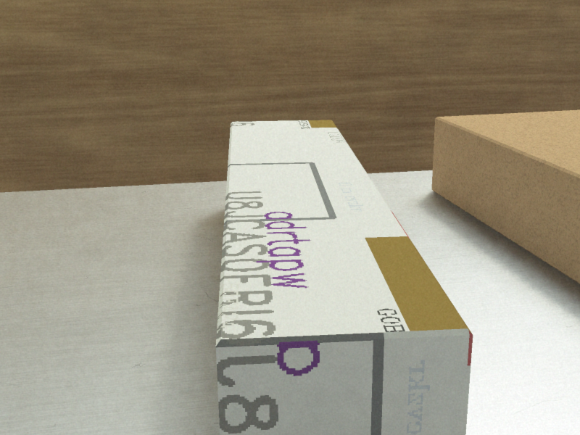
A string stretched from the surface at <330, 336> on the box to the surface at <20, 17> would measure 507 millimeters.
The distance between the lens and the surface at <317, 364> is 123 millimeters.
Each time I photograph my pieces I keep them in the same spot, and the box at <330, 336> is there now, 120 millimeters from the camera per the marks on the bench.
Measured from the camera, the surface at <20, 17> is 546 millimeters away.
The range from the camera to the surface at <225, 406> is 122 millimeters.
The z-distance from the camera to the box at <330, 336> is 120 millimeters.
